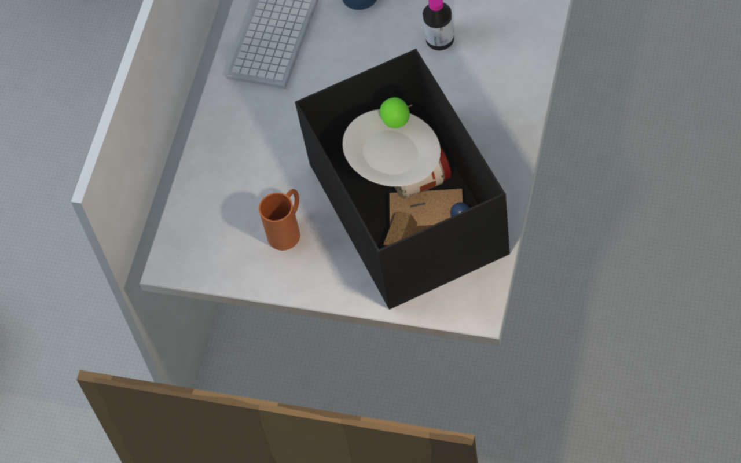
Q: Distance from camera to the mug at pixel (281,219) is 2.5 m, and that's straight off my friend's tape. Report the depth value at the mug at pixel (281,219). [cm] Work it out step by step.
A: Depth ≈ 250.0 cm (given)
So the depth is 250.0 cm.
